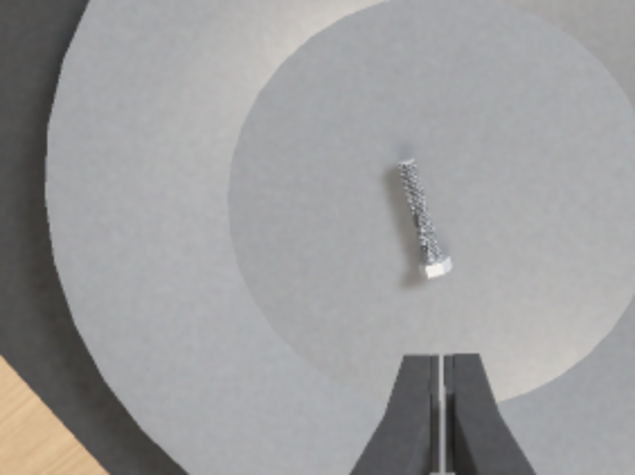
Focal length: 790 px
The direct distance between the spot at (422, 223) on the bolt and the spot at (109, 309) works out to 4.2 in.
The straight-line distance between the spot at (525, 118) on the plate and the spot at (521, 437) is 4.4 in.
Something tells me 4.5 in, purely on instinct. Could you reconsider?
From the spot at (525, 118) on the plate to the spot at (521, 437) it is 4.4 in.
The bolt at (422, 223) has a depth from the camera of 10 in.
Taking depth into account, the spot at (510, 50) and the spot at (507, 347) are 4 in apart.
